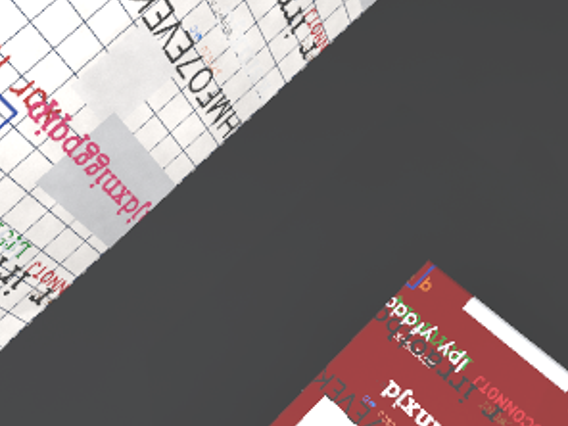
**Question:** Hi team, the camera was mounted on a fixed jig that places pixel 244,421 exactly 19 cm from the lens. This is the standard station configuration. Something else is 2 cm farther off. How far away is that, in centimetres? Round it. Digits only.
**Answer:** 21

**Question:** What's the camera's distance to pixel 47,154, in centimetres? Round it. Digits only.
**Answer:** 35

